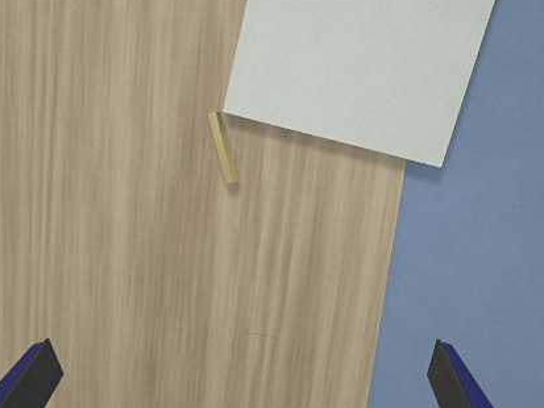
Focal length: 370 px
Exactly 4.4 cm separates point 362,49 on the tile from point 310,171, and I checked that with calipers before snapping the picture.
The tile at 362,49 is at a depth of 11.9 cm.
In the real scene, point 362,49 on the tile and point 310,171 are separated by 4.4 cm, point to point.
